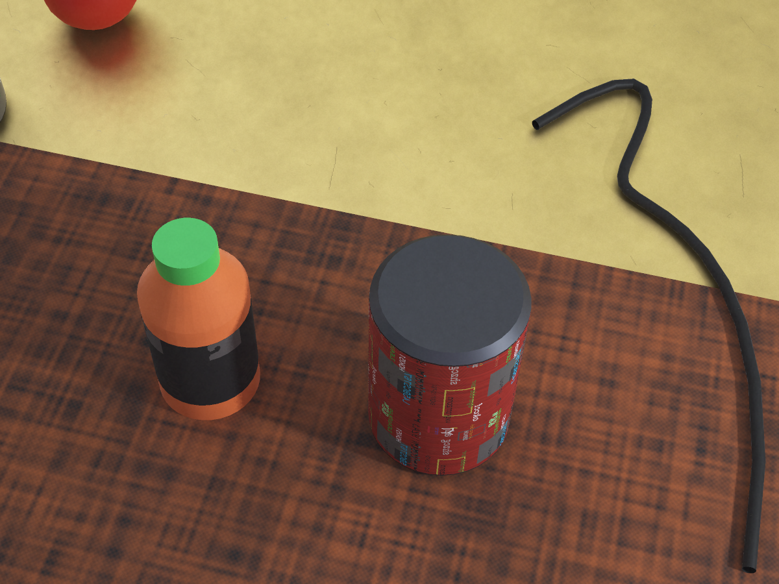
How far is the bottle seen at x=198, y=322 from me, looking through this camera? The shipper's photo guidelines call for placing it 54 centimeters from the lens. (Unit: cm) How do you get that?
Physical size: about 5.2 cm
Endpoints: (144, 326), (252, 311)
Apparent size = sqrt((252 - 144)^2 + (326 - 311)^2) = 109 px
Focal length: about 1220 px
Depth = focal length * physical size / apparent size = 1220 * 5.2 / 109 = 58.2 cm
